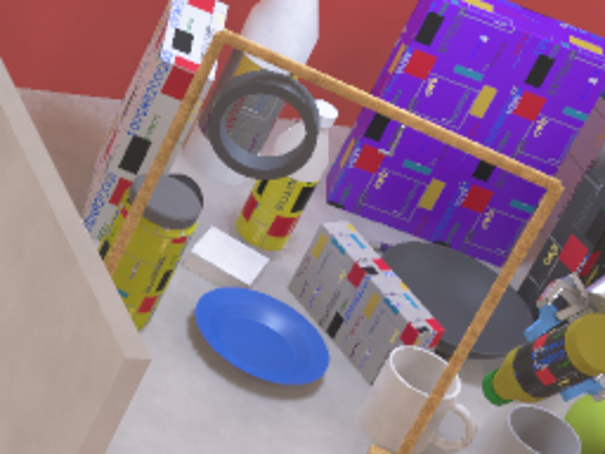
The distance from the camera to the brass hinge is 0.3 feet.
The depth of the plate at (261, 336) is 9.5 feet.
